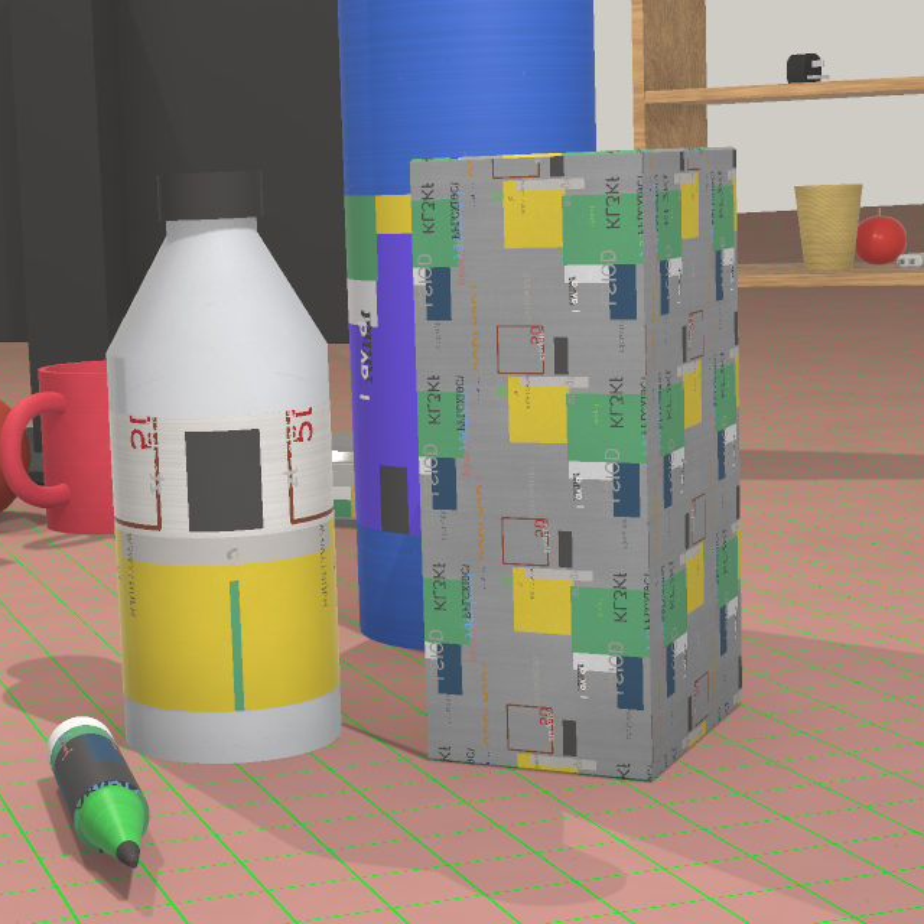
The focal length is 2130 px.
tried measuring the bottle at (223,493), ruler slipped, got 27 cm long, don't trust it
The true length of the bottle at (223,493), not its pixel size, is 16.5 cm.
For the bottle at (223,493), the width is 6.2 cm.
